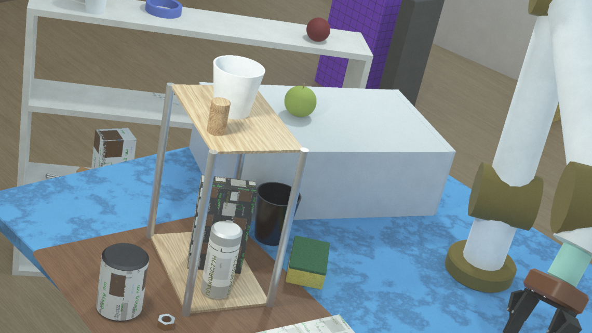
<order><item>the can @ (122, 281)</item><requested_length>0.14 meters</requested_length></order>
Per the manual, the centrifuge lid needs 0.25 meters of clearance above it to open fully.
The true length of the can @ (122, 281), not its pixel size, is 0.13 meters.
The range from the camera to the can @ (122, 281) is 1.47 meters.
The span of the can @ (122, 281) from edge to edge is 0.07 meters.
